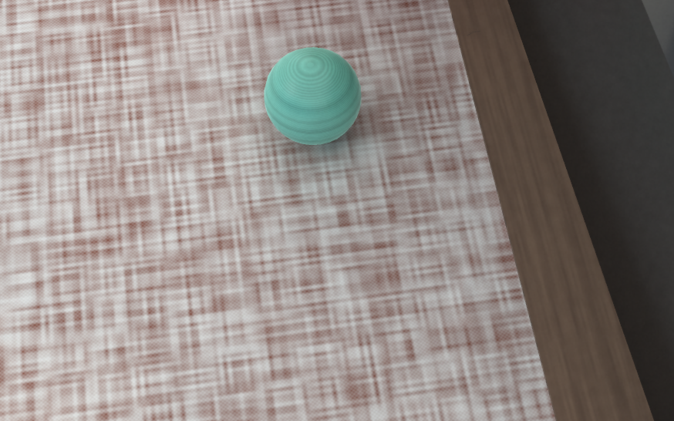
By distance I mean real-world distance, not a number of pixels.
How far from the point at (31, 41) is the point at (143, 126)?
6.2 cm
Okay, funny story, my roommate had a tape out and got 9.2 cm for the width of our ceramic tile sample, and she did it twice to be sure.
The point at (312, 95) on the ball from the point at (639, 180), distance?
12.5 cm
